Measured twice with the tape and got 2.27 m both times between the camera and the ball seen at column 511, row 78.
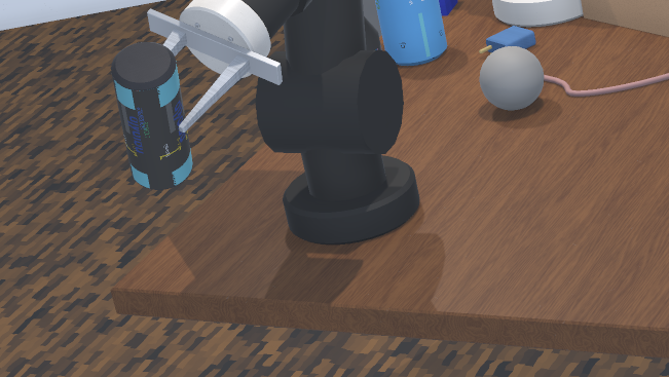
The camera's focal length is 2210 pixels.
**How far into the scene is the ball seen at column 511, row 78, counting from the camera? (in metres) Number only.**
2.27

